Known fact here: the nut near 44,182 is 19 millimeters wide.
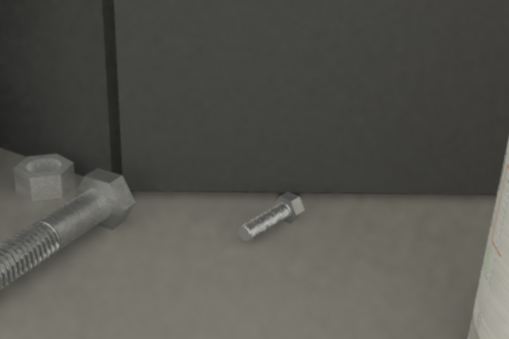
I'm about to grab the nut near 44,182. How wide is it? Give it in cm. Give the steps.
Actual span = 1.9 cm (your figure)
No estimate is needed, so the answer is 1.9 cm.
